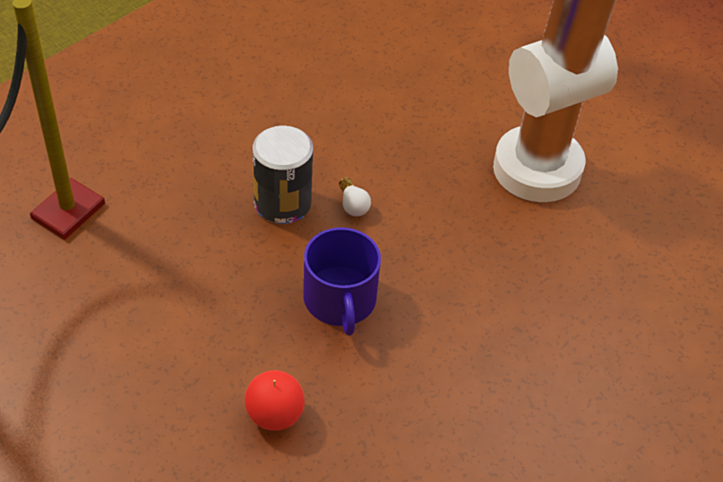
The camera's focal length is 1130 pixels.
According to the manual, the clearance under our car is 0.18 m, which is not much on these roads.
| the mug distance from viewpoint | 1.4 m |
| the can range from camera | 1.4 m |
